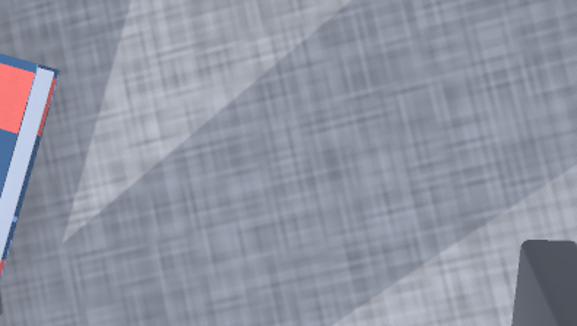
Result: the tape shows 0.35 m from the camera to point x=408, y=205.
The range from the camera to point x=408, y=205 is 0.35 m.
